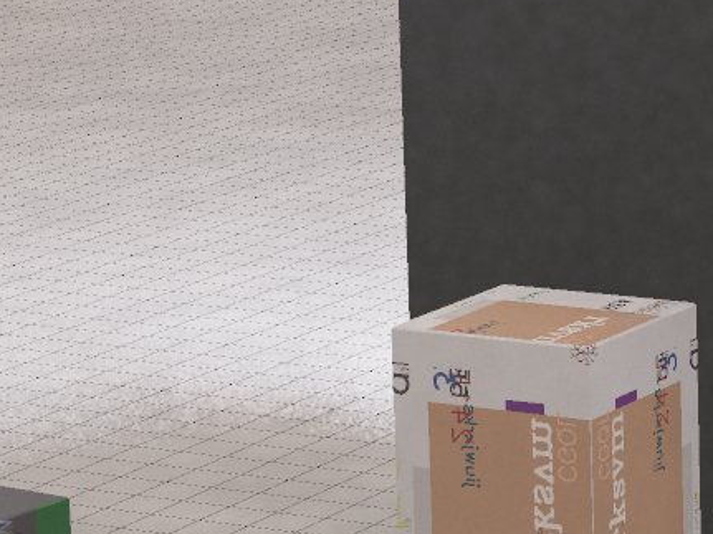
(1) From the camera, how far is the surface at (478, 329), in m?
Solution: 1.37
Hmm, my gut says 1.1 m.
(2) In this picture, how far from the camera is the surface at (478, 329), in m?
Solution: 1.37
